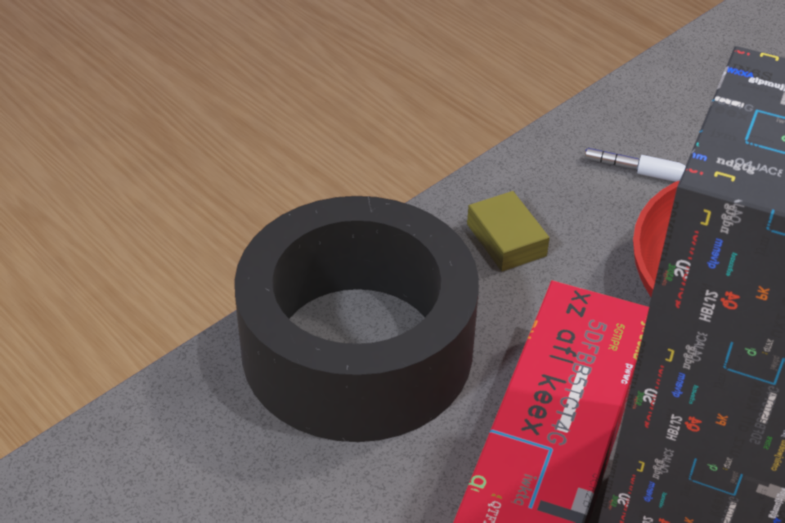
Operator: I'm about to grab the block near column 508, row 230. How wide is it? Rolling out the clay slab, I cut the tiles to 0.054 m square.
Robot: 0.03 m
